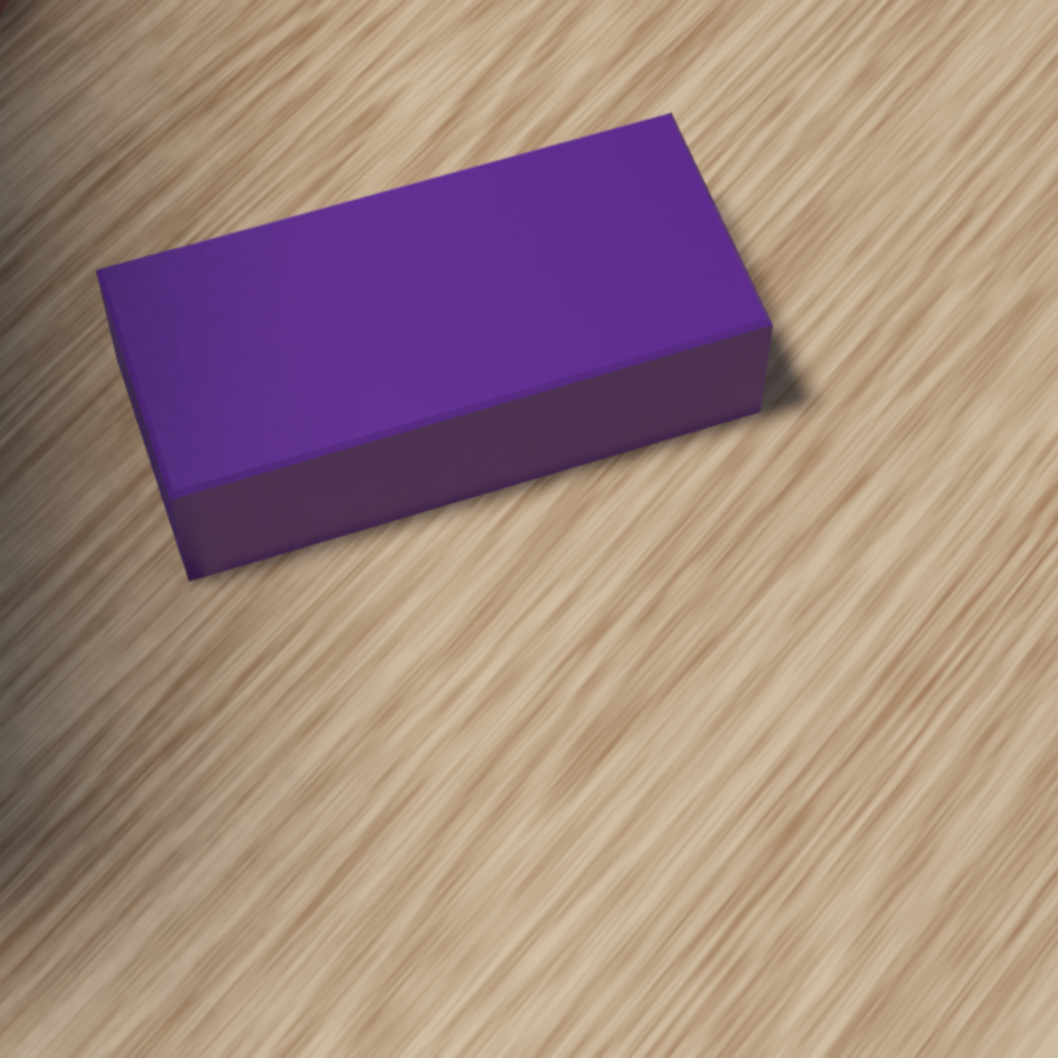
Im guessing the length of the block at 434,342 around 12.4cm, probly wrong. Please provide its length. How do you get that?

Distance from the camera ≈ 42.1 cm
Endpoints: (139, 426), (736, 249)
Size in the image = √((736 - 139)² + (426 - 249)²) = 623 px
Focal length ≈ 2660 px
Actual size = distance from the camera · size in the image / focal length = 42.1 · 623 / 2660 = 9.9 cm
